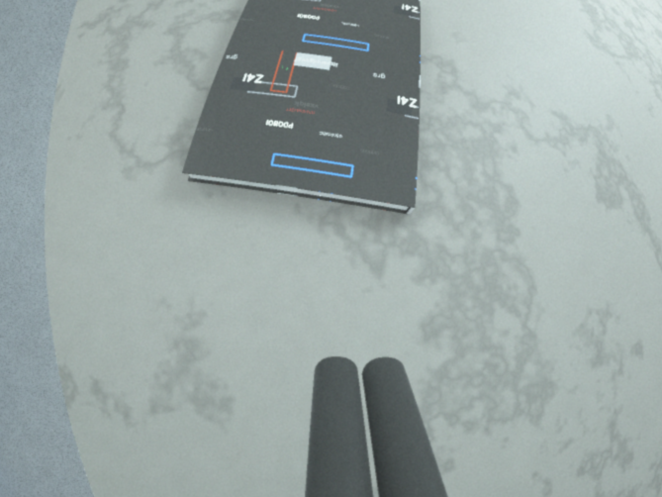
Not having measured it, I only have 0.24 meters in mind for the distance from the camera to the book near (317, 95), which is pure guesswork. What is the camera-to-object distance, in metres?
0.2
